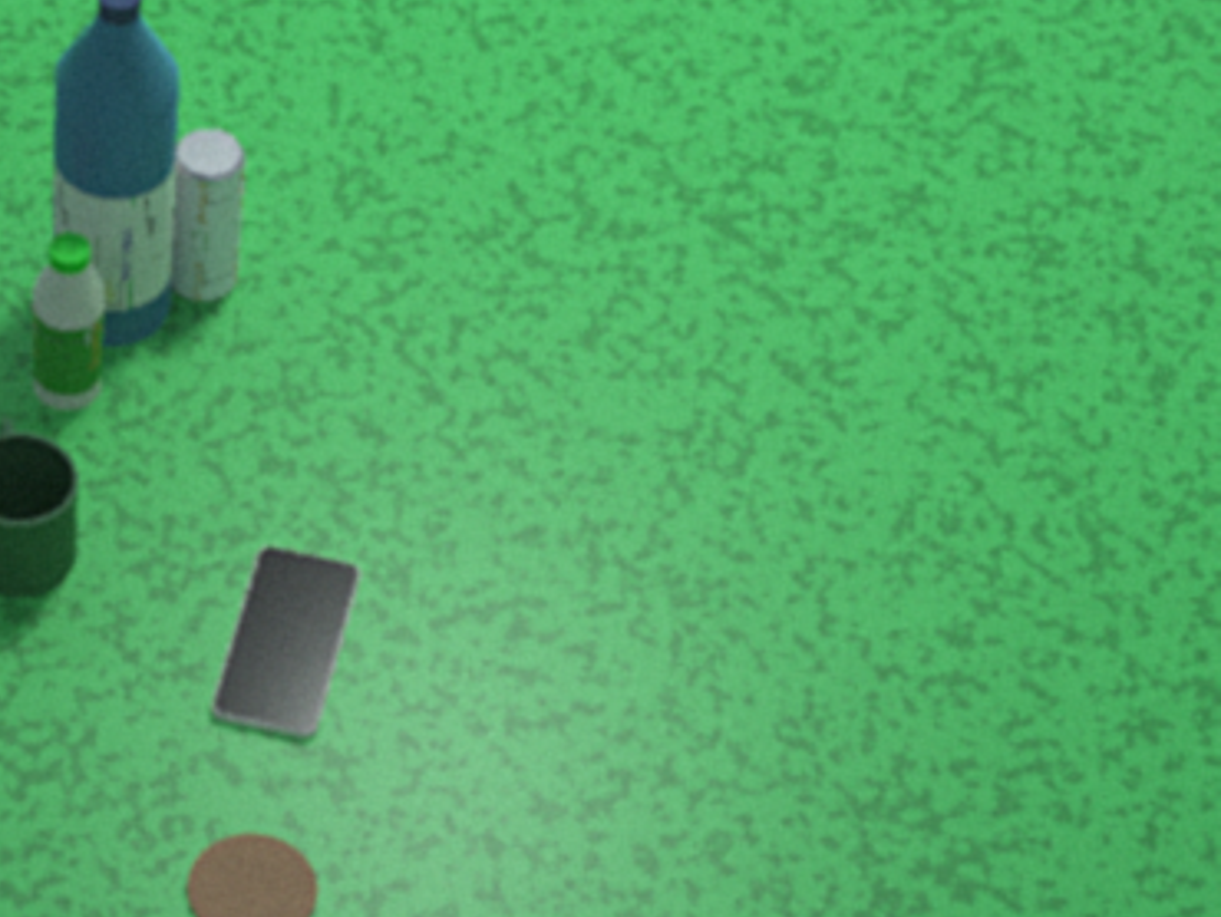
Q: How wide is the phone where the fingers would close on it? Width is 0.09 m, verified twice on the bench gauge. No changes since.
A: 0.09 m
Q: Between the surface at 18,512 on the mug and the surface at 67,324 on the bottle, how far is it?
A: 0.17 m
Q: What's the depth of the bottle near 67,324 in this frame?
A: 3.44 m
